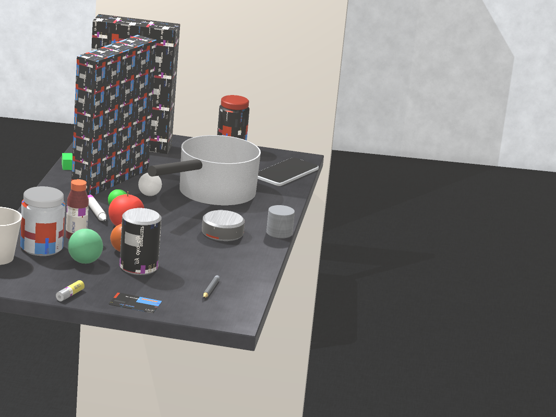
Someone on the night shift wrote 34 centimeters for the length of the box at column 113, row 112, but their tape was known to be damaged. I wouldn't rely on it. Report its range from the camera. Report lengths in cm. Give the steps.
True size ≈ 31.0 cm
Edge pixels: (109, 187), (117, 42)
Size in the image = √((117 − 109)² + (187 − 42)²) = 145 px
Focal length ≈ 1620 px
Depth = focal length × true size / size in the image = 1620 × 31.0 / 145 = 346.3 cm
